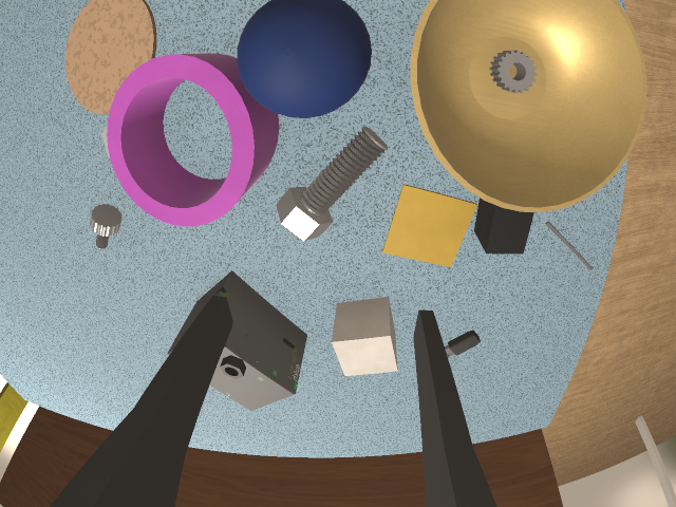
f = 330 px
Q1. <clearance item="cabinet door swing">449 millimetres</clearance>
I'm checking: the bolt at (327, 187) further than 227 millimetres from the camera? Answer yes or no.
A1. No

